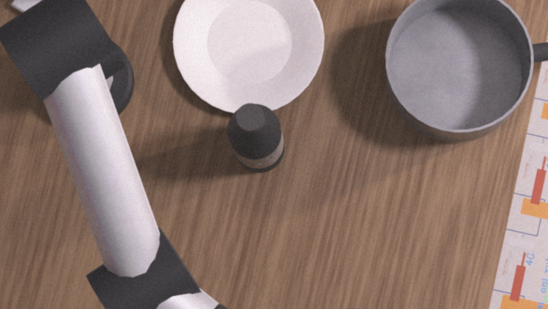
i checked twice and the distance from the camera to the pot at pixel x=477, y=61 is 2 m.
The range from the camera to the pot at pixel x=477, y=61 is 2 m.
